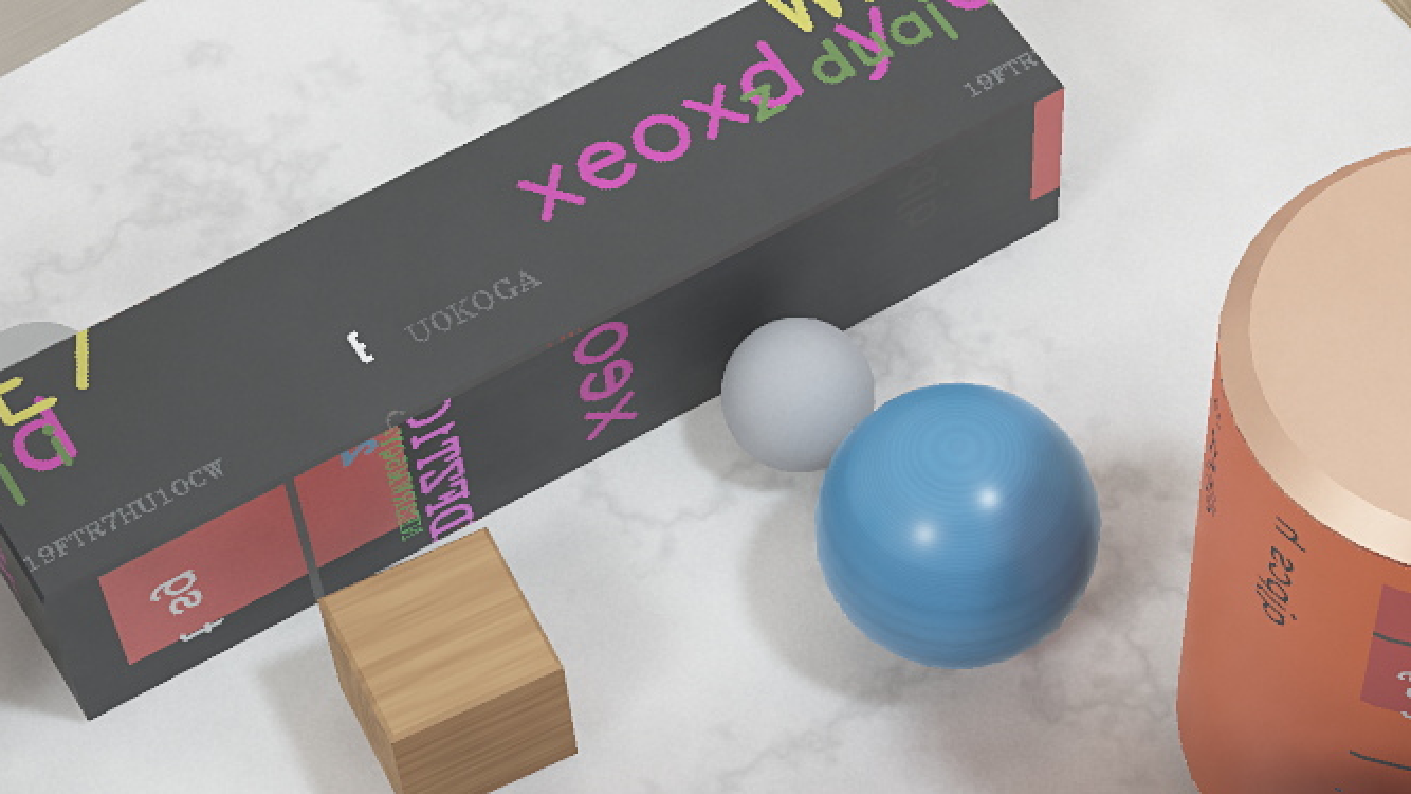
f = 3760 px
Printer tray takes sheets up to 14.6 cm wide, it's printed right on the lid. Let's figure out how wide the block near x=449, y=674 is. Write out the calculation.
Distance ≈ 59.5 cm
Opposite edges: (357, 717), (542, 633)
Apparent span = √((542 − 357)² + (717 − 633)²) = 203 px
Physical span = distance × apparent span / focal length = 59.5 × 203 / 3760 = 3.2 cm
